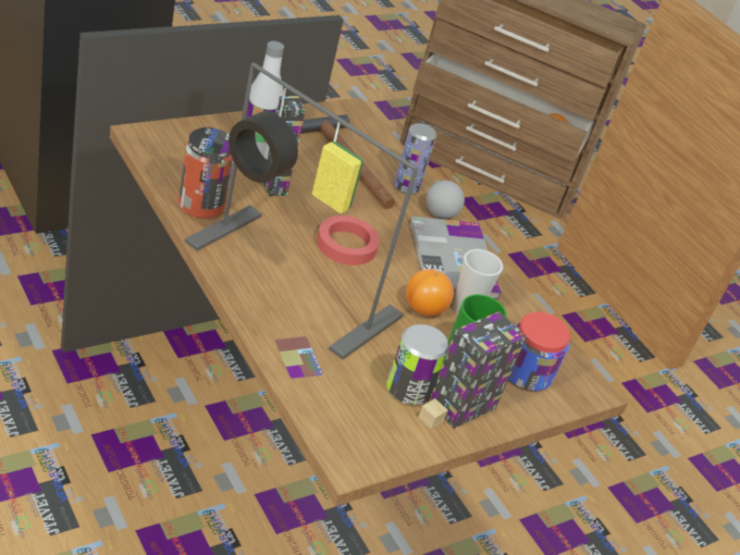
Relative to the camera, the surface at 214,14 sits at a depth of 4.06 metres.
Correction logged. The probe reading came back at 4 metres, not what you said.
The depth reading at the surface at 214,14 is 4 metres.
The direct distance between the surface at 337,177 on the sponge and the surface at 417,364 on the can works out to 0.3 metres.
